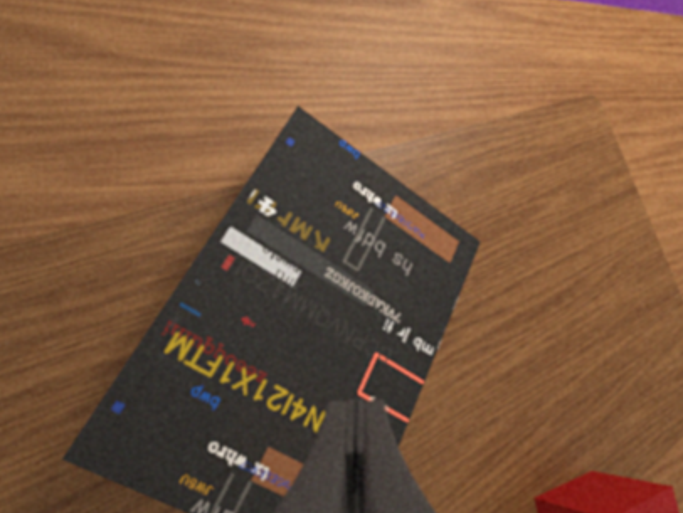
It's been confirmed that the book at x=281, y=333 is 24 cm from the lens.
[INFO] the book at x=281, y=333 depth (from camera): 24 cm
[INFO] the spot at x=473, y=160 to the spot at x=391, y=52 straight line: 10 cm
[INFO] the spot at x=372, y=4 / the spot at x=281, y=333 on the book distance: 26 cm
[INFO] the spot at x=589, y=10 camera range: 47 cm
